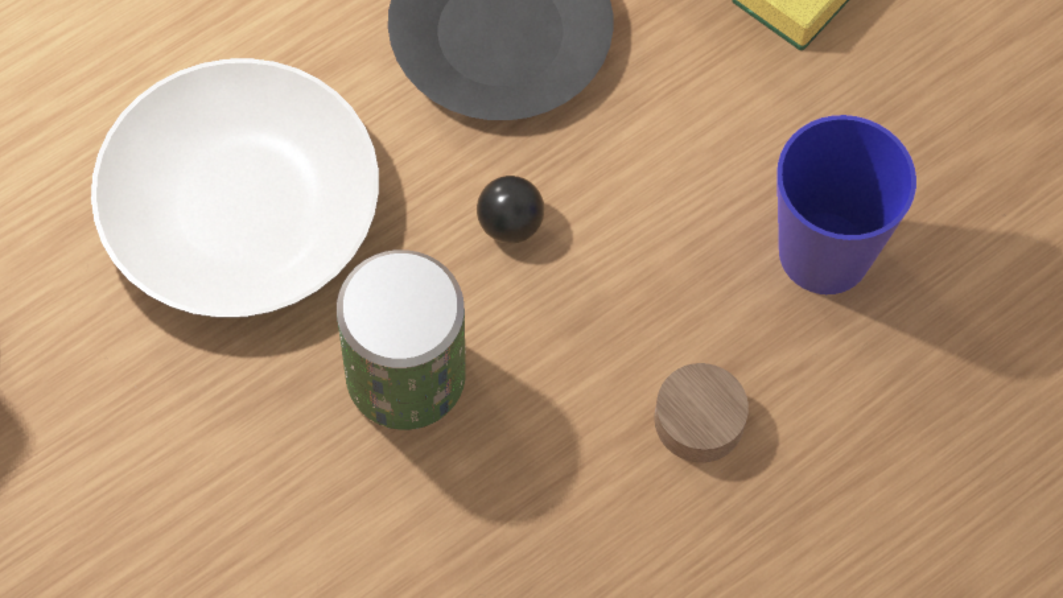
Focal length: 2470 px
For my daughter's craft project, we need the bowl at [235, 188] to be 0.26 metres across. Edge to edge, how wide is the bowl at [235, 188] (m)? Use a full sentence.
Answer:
The span of the bowl at [235, 188] from edge to edge is 0.18 metres.
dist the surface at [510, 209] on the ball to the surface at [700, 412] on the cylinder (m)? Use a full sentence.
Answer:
As the crow flies, the surface at [510, 209] on the ball to the surface at [700, 412] on the cylinder is 0.17 metres.
